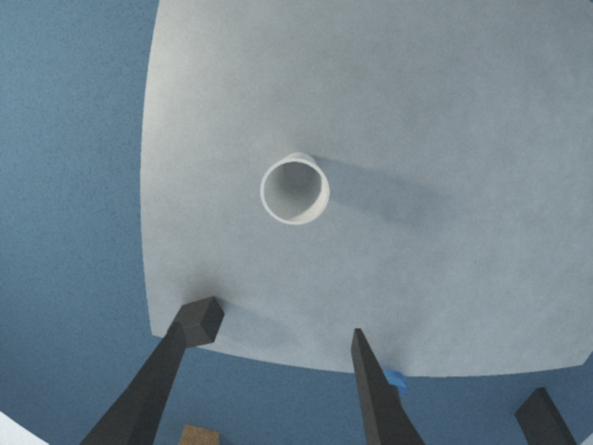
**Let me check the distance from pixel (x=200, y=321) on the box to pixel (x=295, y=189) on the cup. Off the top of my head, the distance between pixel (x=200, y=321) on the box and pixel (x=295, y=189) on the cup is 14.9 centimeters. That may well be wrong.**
They're about 22.6 centimeters apart.

